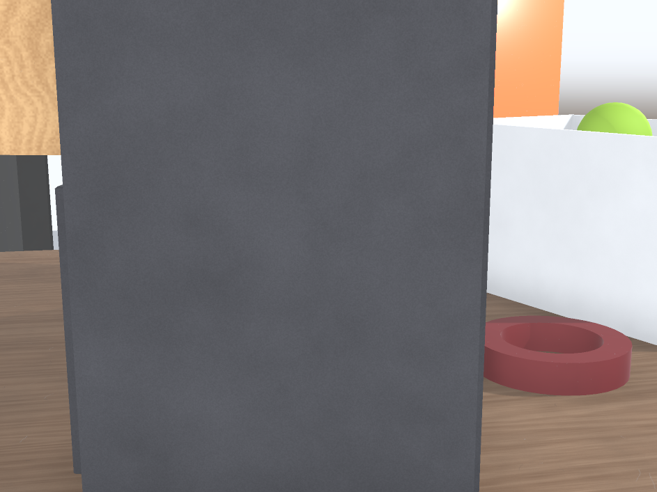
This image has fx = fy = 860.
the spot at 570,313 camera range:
78 centimetres
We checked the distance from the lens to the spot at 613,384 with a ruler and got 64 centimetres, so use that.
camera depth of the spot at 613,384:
64 centimetres
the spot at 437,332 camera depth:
43 centimetres
